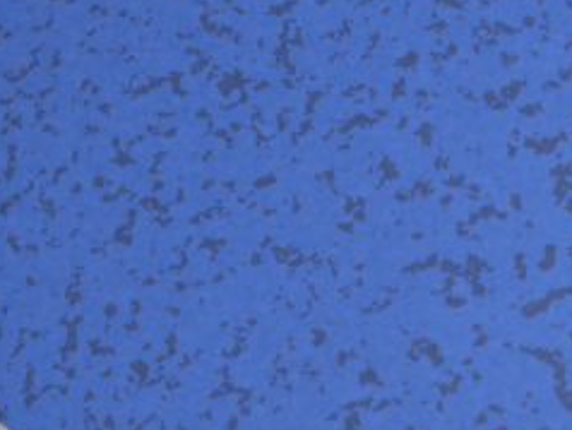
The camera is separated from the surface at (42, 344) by 231 millimeters.
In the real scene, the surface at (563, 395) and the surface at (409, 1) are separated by 105 millimeters, point to point.
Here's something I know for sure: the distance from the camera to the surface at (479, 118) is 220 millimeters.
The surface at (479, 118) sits 220 millimeters from the camera.
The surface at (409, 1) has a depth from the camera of 240 millimeters.
